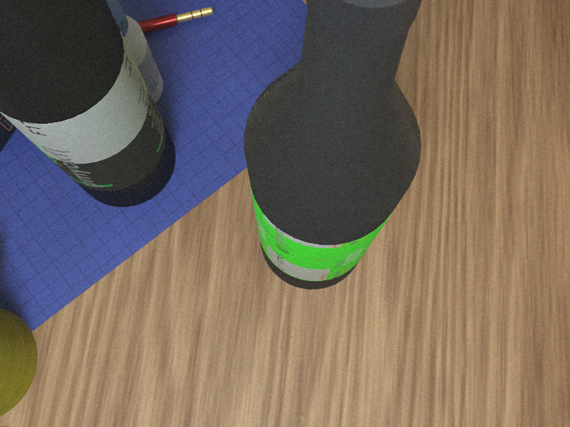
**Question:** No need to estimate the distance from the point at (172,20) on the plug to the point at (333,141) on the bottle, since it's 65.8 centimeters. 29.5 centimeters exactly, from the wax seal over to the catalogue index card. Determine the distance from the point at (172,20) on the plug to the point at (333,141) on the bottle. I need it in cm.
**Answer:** 65.8 centimeters

